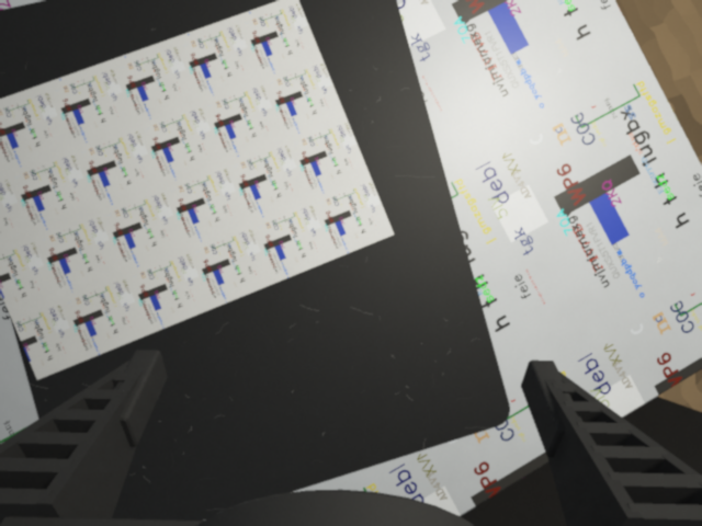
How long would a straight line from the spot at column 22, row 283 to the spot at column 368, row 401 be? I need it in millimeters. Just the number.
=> 282
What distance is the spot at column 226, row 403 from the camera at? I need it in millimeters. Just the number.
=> 365
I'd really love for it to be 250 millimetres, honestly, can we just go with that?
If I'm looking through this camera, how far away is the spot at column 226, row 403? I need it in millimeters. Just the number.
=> 365
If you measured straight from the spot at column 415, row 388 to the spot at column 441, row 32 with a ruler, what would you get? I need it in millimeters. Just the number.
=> 295
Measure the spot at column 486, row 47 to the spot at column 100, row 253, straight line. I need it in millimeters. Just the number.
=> 354
